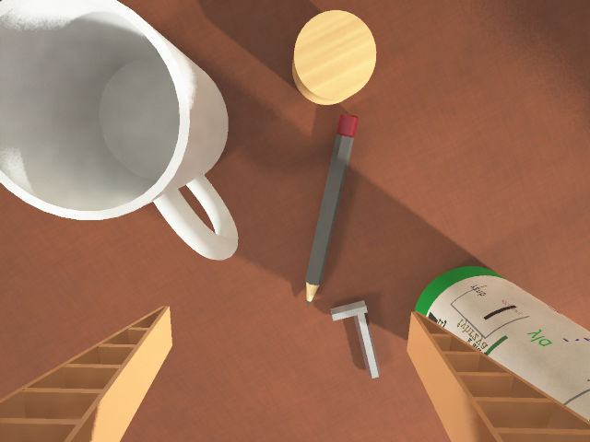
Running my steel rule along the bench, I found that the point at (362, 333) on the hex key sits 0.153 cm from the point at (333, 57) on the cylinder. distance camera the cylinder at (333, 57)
0.157 metres.
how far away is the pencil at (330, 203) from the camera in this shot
It's 0.192 metres away.
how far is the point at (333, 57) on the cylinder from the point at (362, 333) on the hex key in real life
Roughly 0.153 metres. The 0.153 cm figure must have the wrong number or unit.
